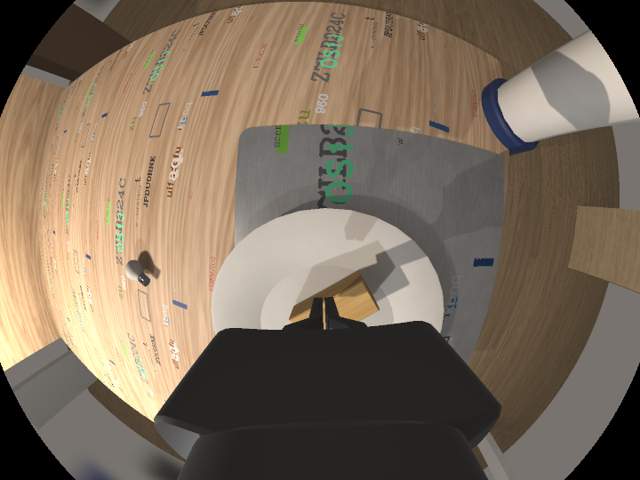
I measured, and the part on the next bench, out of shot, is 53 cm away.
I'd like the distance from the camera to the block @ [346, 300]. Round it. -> The block @ [346, 300] is at a depth of 15 cm.
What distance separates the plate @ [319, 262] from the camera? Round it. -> The plate @ [319, 262] is at a depth of 18 cm.
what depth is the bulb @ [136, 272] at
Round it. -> The bulb @ [136, 272] is at a depth of 18 cm.
